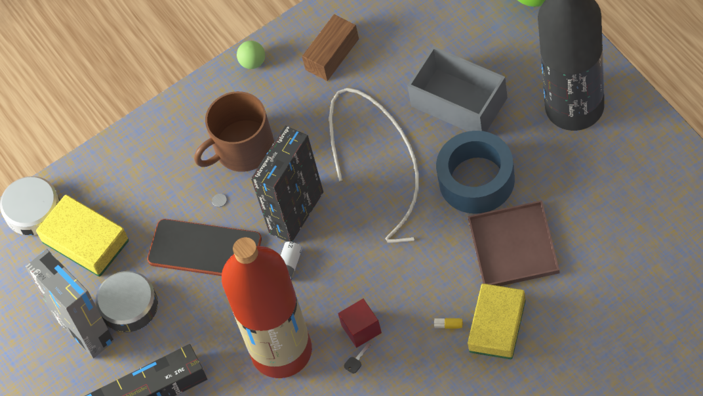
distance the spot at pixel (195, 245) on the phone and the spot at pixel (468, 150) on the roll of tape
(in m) About 0.42 meters apart.
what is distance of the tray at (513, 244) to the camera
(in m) It's roughly 3.05 meters from the lens.
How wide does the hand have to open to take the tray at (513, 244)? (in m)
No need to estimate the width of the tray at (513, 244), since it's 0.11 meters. 0.11 meters, as you mentioned.
